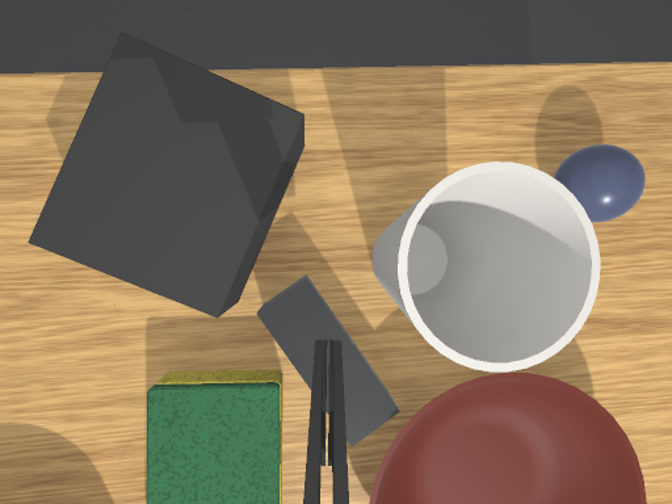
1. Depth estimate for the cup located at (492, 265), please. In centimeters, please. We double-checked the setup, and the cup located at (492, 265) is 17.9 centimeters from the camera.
17.9 centimeters.
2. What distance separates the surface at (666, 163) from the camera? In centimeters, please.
23.9 centimeters.
